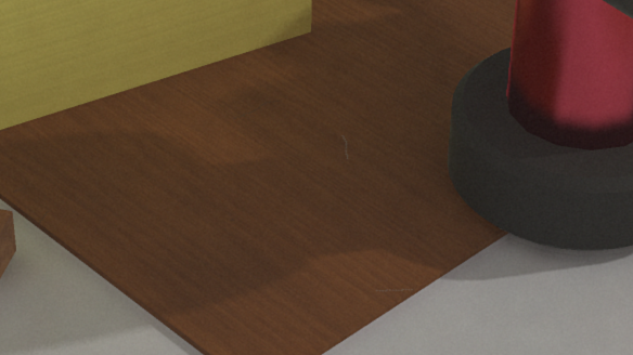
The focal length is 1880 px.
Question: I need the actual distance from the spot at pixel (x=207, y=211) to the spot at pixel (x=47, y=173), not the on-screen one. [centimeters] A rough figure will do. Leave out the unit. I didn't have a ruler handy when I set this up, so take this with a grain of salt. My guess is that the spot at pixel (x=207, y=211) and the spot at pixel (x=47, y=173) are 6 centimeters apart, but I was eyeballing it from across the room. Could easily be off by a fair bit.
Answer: 7

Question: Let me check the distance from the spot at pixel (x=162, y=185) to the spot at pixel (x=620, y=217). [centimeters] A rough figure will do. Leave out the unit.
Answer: 18

